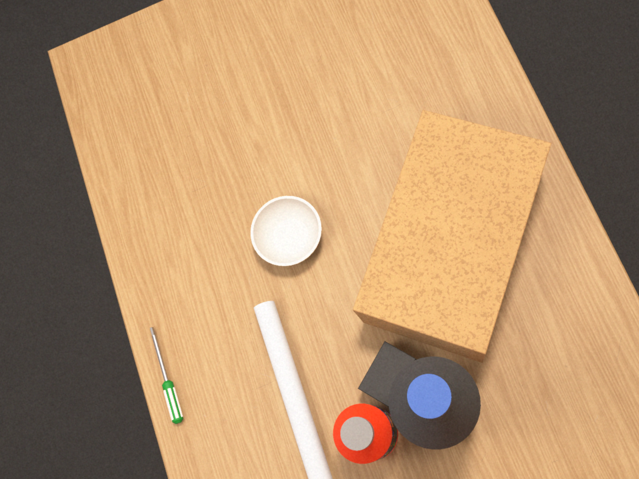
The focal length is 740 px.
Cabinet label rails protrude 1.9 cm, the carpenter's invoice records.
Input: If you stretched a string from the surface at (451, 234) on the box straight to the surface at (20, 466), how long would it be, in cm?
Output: 145.1
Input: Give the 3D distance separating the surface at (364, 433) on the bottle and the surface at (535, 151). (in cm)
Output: 32.8
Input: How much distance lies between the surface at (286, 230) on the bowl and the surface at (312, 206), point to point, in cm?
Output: 4.9
